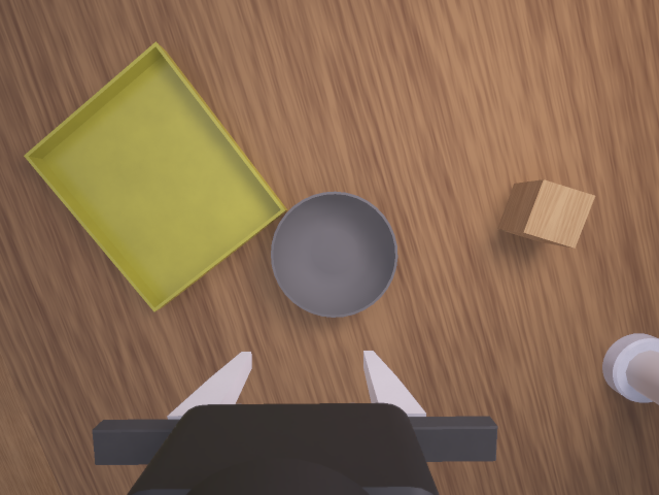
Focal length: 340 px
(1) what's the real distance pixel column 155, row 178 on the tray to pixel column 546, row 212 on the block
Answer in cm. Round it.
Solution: 48 centimeters
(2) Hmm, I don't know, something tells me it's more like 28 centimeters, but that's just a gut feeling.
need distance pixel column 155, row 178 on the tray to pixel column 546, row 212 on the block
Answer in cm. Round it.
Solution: 48 centimeters
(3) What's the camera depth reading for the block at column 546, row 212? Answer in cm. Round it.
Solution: 38 centimeters
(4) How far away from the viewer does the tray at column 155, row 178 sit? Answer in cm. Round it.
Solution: 44 centimeters
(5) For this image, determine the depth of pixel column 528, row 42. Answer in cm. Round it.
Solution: 41 centimeters
